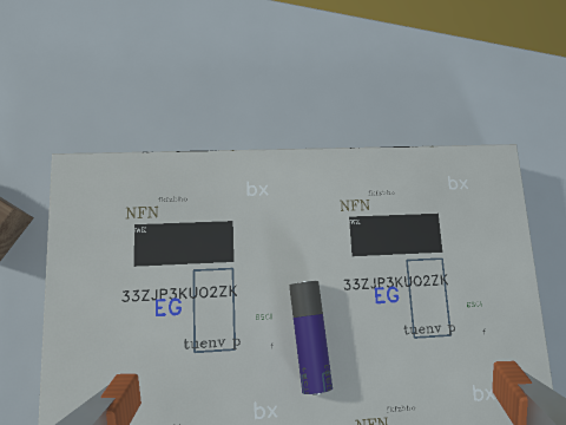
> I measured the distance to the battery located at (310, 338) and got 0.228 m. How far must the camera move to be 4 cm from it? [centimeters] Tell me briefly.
That comes to 18.8 cm.
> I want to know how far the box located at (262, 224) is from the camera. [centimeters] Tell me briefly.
25.3 cm from the camera.
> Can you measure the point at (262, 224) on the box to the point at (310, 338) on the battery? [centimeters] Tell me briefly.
I get 6.1 cm.
